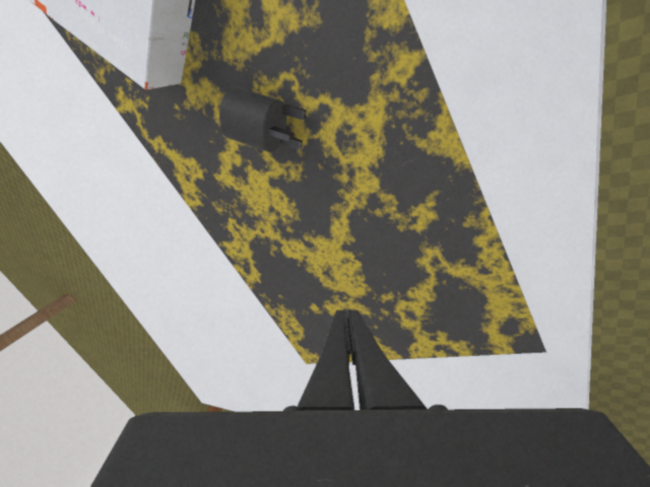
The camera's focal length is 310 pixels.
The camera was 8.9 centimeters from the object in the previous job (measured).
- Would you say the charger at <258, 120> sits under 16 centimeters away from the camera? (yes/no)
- No
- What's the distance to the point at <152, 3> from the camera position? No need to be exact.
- 19 centimeters
